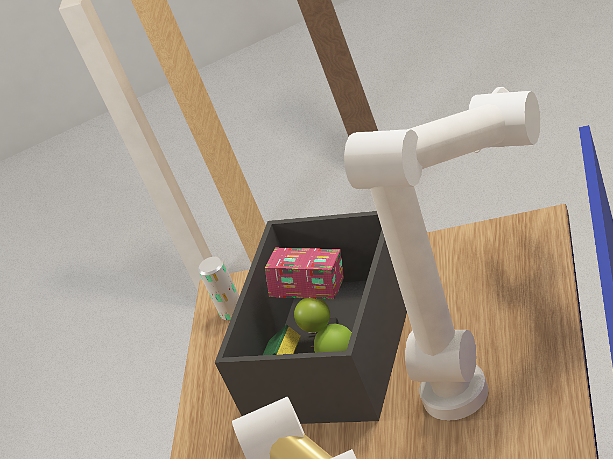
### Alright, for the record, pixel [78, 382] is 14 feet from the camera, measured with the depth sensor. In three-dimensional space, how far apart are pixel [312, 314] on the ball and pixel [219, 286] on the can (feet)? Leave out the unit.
0.9

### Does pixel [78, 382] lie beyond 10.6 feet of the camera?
yes

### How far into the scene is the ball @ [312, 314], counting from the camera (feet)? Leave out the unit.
8.7

